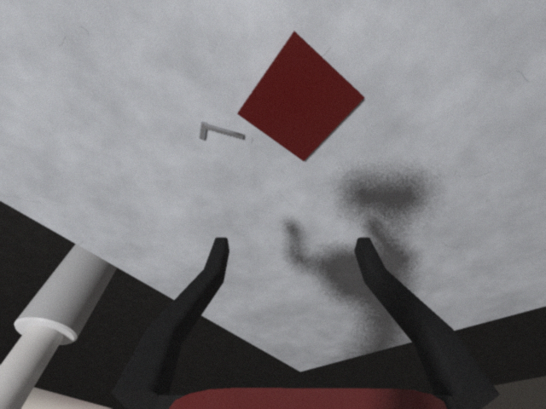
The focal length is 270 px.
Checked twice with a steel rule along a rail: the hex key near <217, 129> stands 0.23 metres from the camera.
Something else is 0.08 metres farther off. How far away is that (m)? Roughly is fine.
0.31 metres
